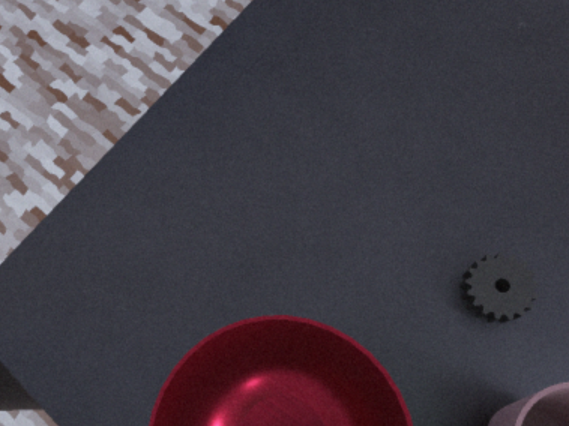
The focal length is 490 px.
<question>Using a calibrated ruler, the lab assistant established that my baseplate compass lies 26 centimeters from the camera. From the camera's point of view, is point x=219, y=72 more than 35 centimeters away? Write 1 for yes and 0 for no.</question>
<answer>1</answer>
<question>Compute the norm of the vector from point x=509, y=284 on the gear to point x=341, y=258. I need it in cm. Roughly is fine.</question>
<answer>roughly 13 centimeters</answer>
